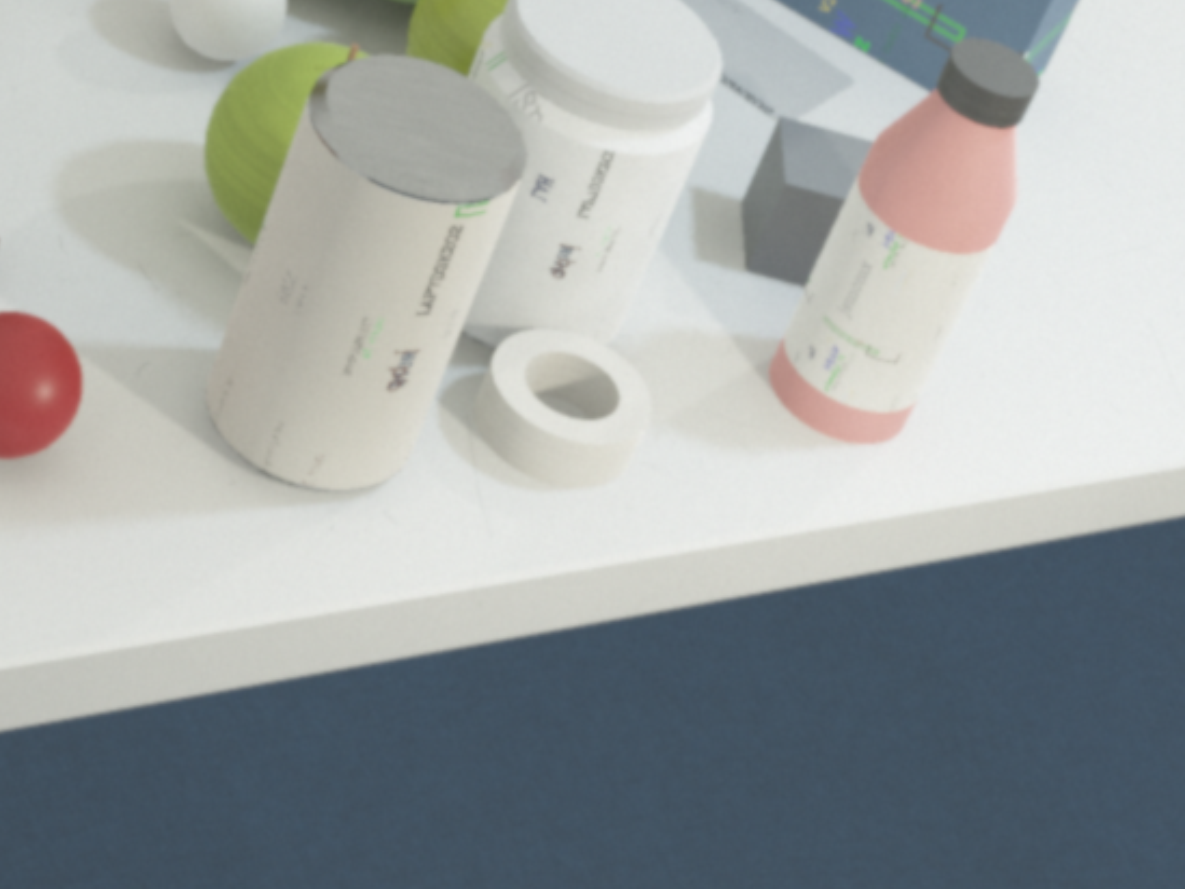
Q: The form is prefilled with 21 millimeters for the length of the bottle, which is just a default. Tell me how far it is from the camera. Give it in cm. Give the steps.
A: Physical span ≈ 14.5 cm
Opposite edges: (816, 428), (1006, 48)
Apparent span = √((1006 - 816)² + (428 - 48)²) = 425 px
Focal length ≈ 3510 px
Distance = focal length · physical span / apparent span = 3510 · 14.5 / 425 = 119.8 cm
